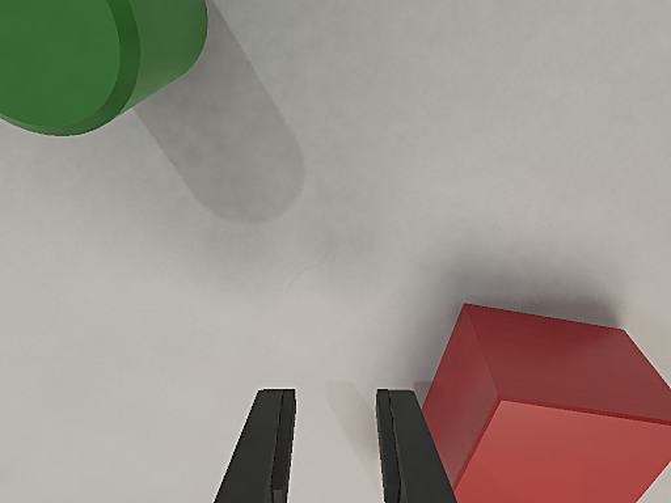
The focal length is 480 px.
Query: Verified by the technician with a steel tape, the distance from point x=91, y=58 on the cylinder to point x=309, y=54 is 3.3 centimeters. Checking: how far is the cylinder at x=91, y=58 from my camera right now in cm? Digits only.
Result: 4.2
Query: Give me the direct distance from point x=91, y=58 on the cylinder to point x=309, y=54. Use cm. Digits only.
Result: 3.3
